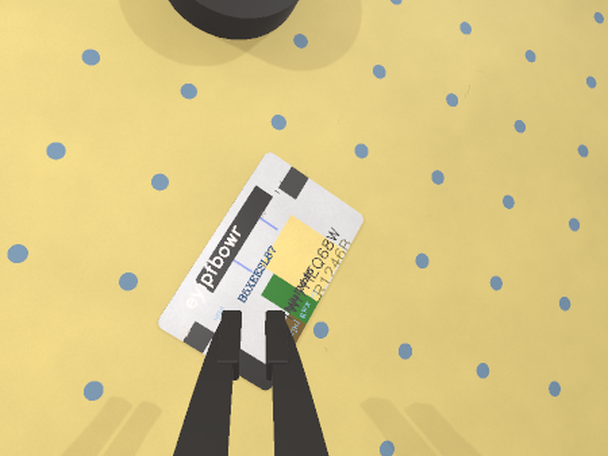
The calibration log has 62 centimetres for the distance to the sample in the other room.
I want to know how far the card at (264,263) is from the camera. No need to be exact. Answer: 19 centimetres
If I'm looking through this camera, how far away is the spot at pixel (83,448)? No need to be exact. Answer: 16 centimetres
